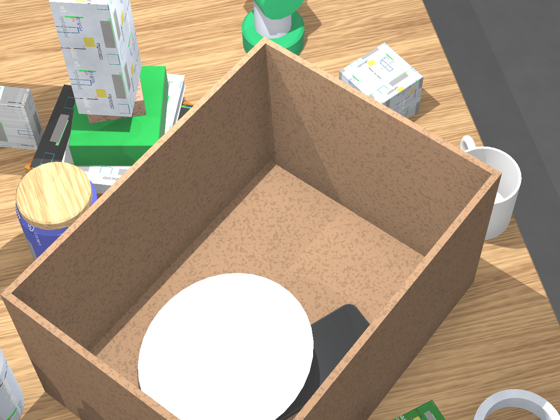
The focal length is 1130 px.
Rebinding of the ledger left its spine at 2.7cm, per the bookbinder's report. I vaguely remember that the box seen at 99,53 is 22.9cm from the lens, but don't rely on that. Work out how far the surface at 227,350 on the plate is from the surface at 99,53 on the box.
34.9cm
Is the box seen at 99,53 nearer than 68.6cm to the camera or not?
No
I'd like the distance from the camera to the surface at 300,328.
121.8cm
